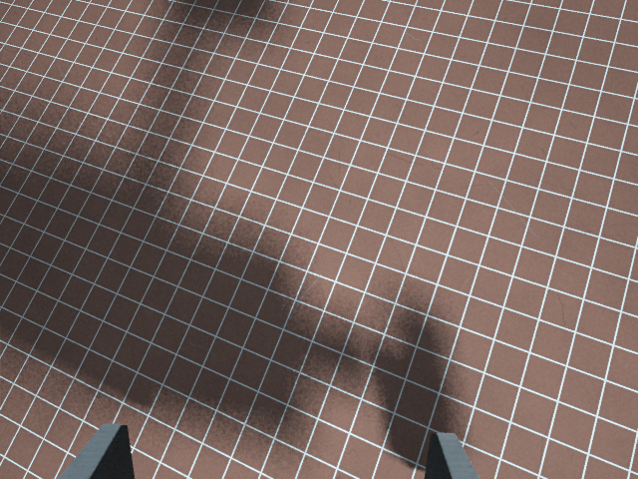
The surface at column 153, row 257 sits 15.6 centimeters from the camera.
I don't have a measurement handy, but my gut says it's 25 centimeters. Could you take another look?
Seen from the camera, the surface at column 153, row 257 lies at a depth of 15.6 centimeters.
